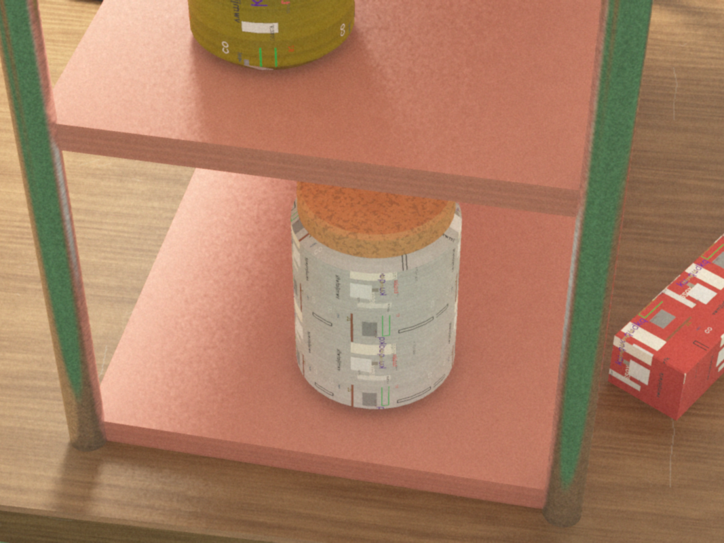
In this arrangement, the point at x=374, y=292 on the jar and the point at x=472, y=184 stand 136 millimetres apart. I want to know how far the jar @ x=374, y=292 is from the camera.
930 millimetres.
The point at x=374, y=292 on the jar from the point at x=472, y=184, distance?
136 millimetres.
